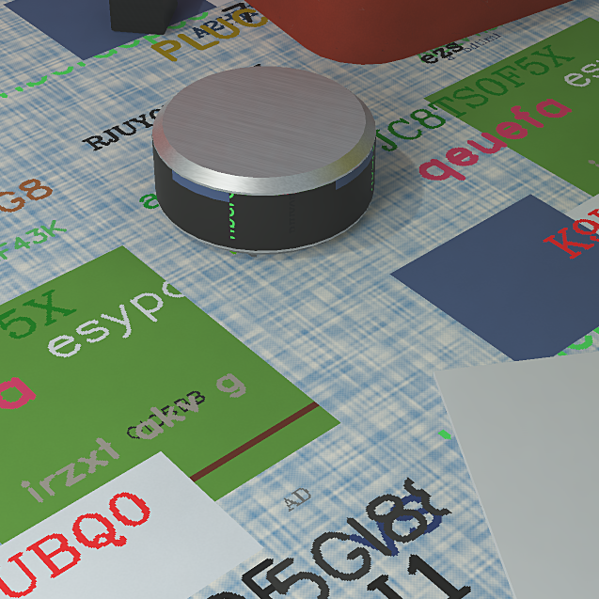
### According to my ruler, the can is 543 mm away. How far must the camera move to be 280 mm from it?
263 mm

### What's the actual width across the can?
82 mm

